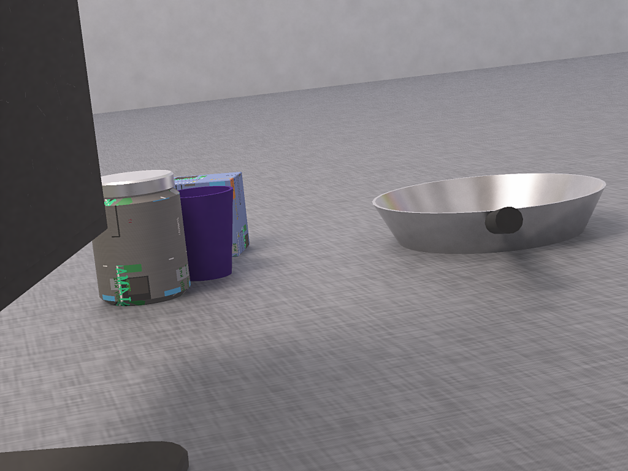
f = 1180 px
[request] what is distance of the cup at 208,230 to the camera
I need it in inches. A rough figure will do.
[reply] Looks like 45 inches.
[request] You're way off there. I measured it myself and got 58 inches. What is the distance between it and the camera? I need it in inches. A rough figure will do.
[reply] I'll go with the given 58 inches.
